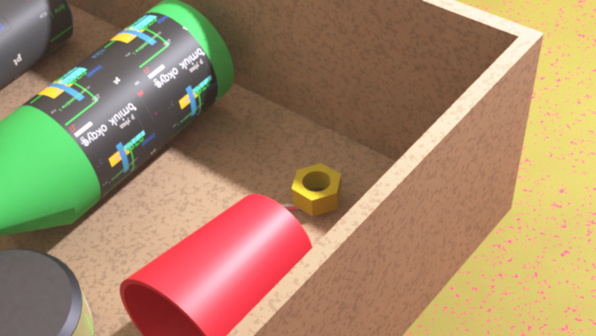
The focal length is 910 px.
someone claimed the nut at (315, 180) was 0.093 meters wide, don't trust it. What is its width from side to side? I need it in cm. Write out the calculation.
Distance ≈ 51.1 cm
Endpoints: (292, 189), (340, 189)
Apparent size = 340 − 292 = 48 px
True size = distance × apparent size ÷ focal length = 51.1 × 48 ÷ 910 = 2.7 cm
